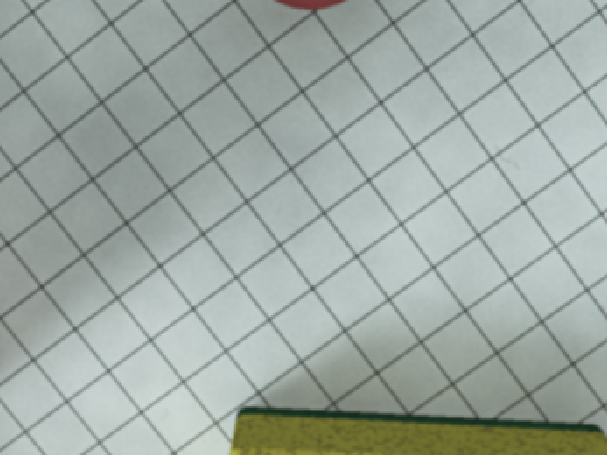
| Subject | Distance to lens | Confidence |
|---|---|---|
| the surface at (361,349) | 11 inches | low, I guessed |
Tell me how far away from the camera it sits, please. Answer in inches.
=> 12.1
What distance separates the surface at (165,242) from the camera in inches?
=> 11.8
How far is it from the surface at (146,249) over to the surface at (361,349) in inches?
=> 2.9
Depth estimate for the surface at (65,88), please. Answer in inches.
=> 11.5
